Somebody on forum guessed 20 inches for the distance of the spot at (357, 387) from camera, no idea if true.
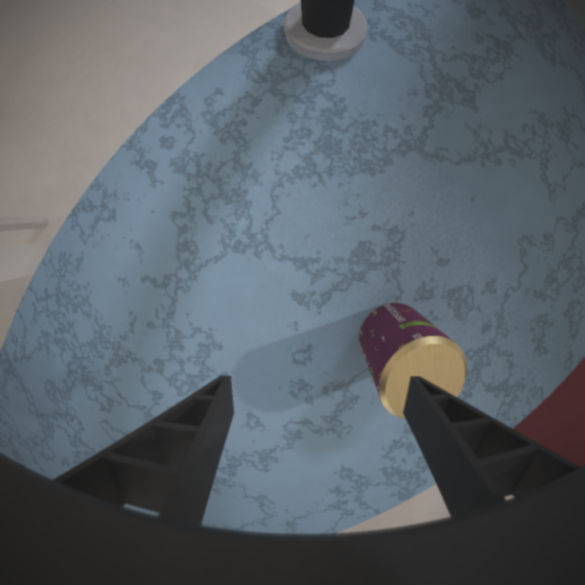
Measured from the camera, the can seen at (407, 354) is 7.7 inches away.
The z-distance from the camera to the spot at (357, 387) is 12.7 inches.
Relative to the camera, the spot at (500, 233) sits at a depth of 10.9 inches.
